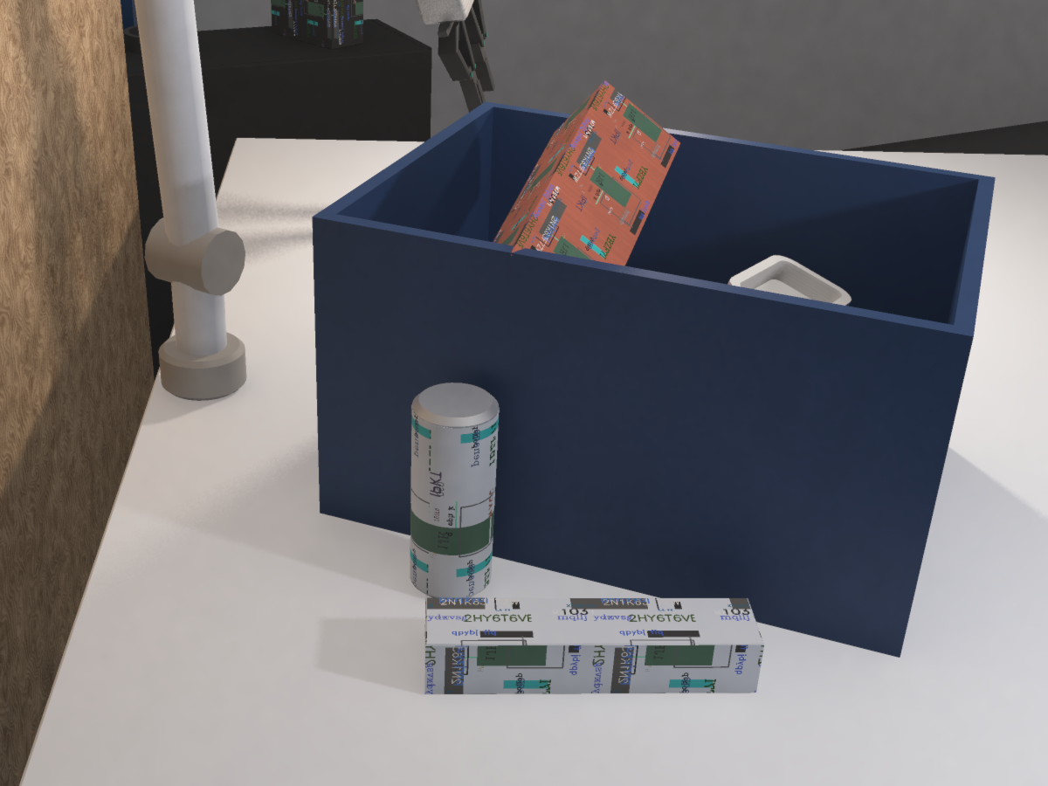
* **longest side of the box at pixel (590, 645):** 7.7 in
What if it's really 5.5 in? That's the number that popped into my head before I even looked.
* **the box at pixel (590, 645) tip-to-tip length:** 7.7 in
